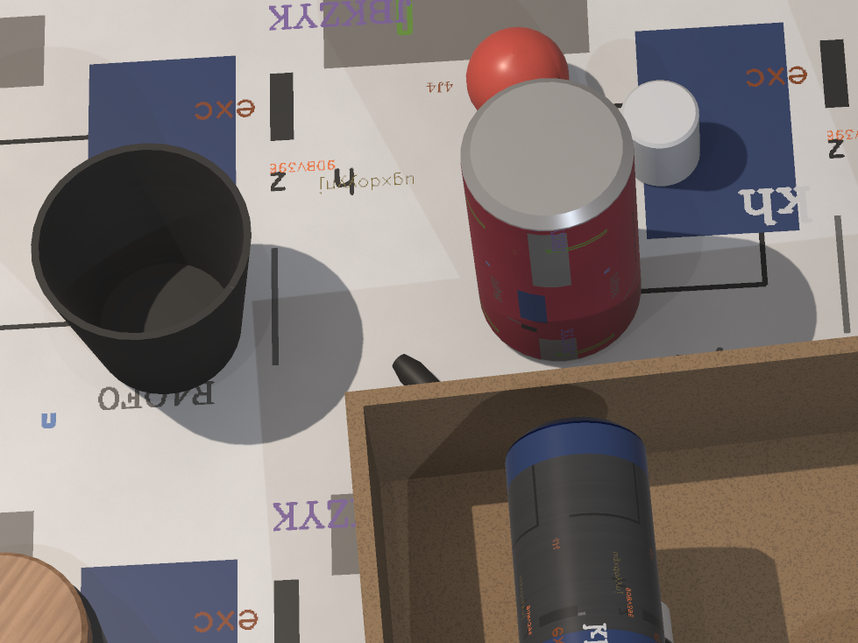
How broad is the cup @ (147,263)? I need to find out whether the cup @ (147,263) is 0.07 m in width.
Approx. 0.09 m.
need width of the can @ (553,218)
Approx. 0.06 m.
